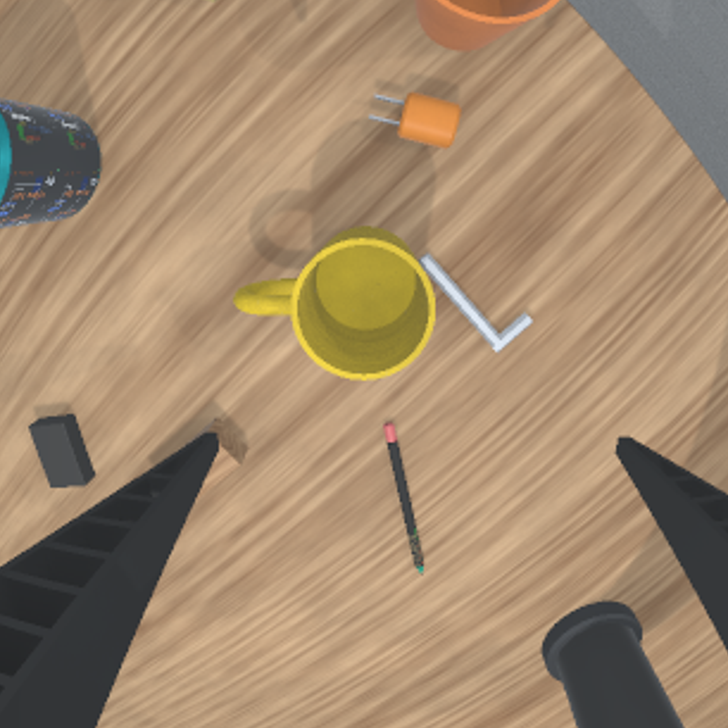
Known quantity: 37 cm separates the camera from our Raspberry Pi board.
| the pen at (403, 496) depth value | 38 cm |
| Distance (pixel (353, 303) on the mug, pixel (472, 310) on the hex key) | 7 cm |
